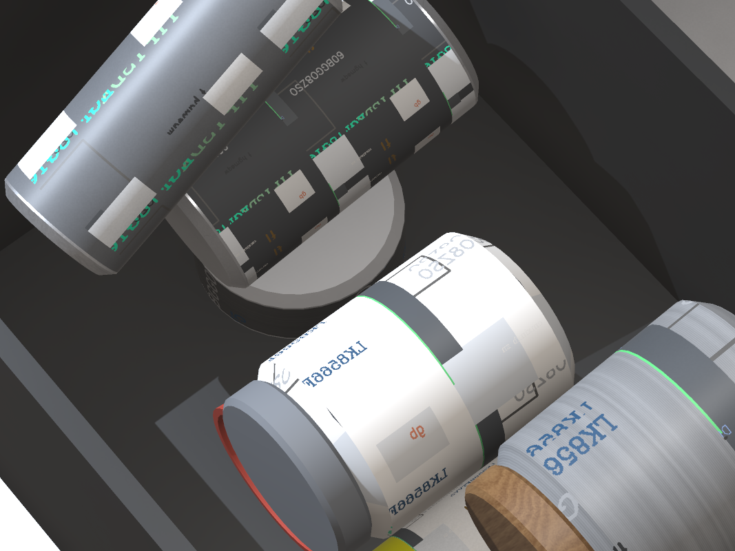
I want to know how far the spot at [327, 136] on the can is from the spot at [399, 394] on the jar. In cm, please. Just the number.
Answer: 13.1
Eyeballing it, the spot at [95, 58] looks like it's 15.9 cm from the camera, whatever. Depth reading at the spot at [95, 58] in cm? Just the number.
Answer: 120
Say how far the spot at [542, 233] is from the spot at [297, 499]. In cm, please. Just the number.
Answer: 21.2
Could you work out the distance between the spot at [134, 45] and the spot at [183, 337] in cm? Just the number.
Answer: 16.1
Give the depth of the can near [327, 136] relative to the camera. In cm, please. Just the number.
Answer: 116.6
